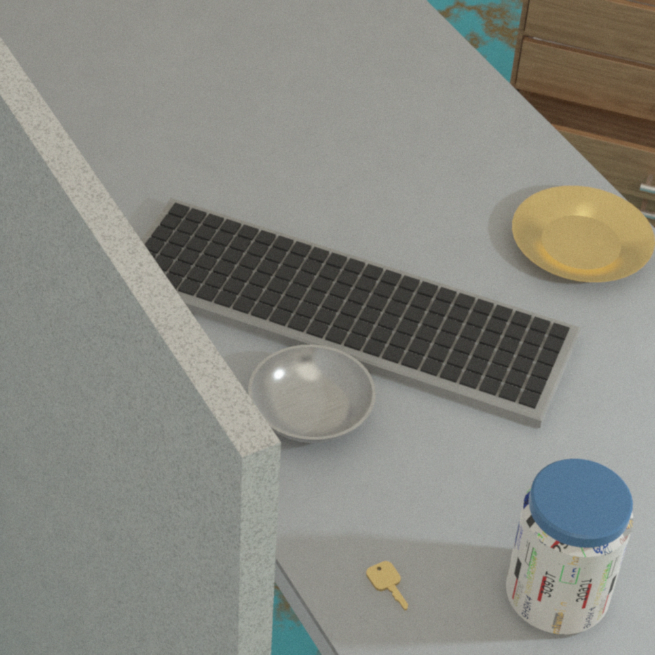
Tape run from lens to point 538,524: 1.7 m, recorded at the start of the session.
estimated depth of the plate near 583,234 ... 2.25 m.
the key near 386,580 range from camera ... 1.83 m.
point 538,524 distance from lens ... 1.7 m.
